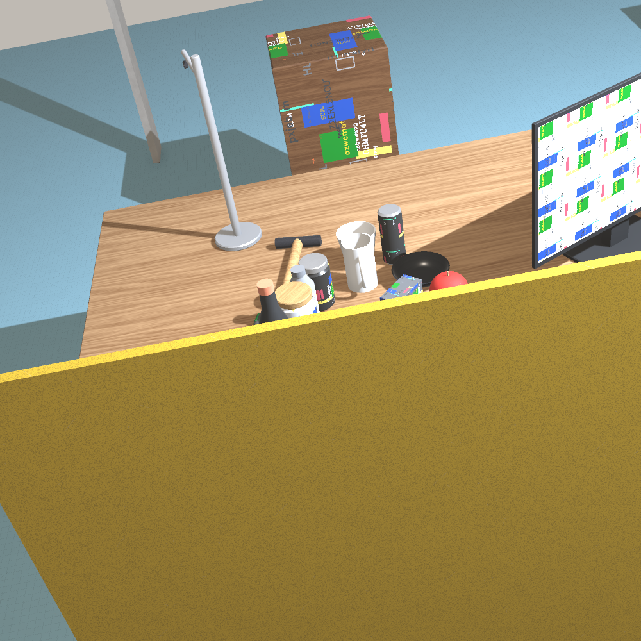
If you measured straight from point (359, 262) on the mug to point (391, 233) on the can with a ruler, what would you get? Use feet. 0.4 ft
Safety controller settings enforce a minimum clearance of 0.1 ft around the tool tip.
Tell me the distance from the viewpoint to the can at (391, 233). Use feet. 6.3 ft
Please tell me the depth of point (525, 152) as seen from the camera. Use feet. 7.6 ft
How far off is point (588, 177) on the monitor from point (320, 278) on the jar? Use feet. 1.9 ft
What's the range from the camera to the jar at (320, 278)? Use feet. 6 ft
